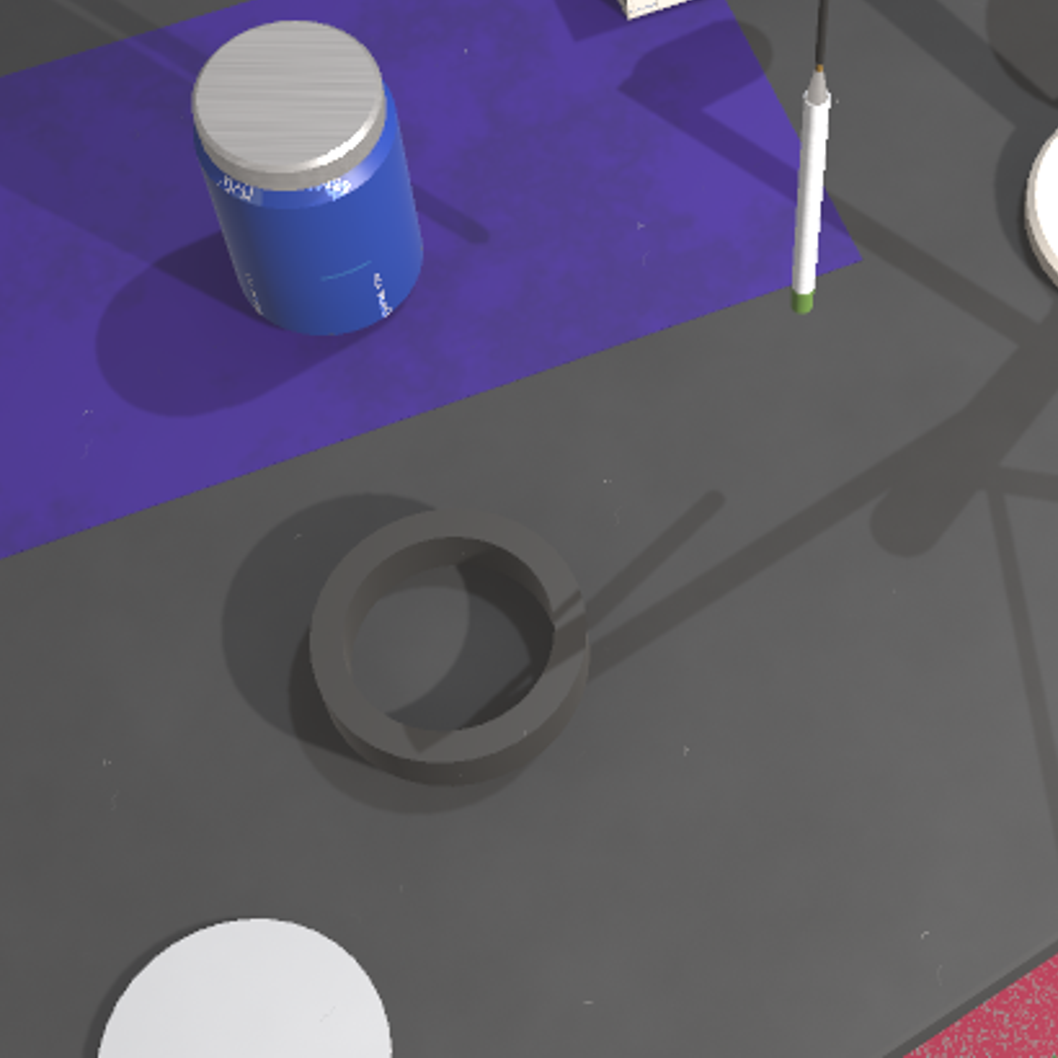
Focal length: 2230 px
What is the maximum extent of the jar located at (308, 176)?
12.5 centimeters
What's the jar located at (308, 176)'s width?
7 centimeters
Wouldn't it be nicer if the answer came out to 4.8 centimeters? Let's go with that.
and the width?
7 centimeters
